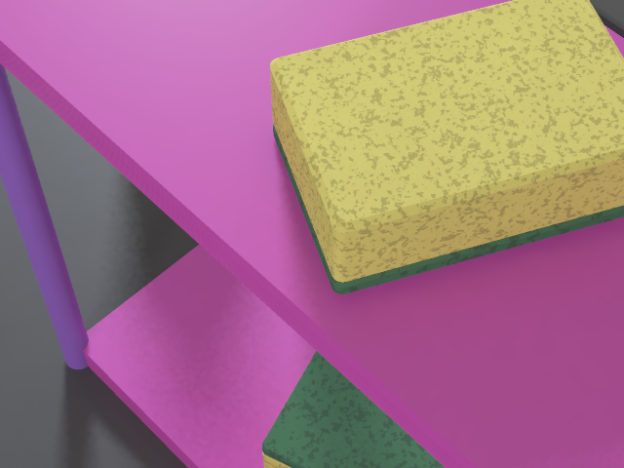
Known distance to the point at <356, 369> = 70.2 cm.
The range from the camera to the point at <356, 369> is 70.2 cm.
